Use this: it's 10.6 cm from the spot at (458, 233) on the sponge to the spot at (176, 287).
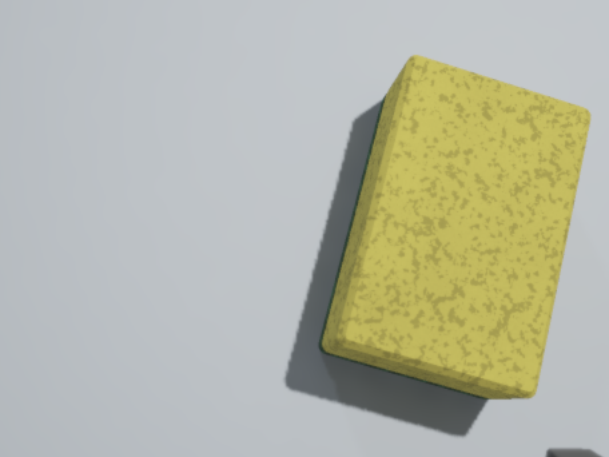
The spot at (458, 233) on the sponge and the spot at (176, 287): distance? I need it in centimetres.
10.6
